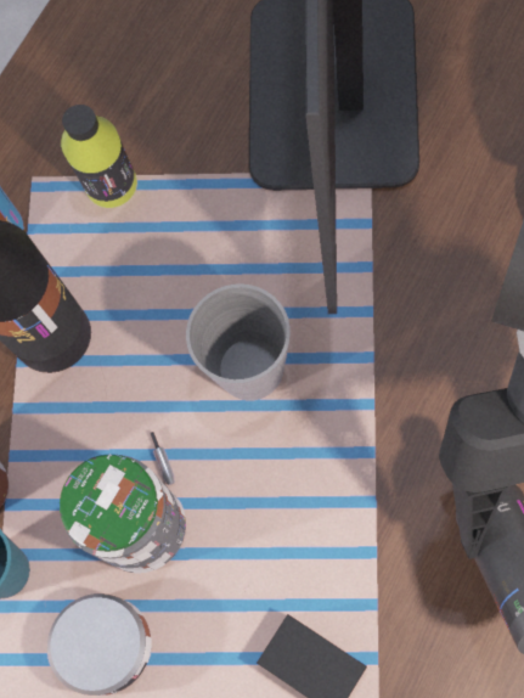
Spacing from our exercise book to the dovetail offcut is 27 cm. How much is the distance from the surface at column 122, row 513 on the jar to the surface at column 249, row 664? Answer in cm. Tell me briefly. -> About 20 cm.
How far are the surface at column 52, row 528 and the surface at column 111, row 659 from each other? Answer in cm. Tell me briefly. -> The distance is about 14 cm.
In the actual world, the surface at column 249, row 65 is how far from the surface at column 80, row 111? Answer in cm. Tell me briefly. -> Roughly 21.9 cm in a straight line.
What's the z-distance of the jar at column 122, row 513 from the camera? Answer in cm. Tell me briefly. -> The jar at column 122, row 513 sits about 89.7 cm away.
